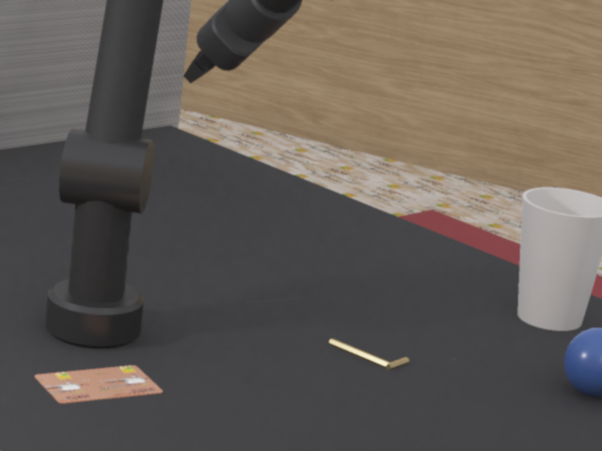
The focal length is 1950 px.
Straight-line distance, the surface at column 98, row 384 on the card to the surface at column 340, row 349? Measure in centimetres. approximately 23 cm
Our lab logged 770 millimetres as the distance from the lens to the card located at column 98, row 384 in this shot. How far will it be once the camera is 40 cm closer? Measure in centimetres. 37 cm
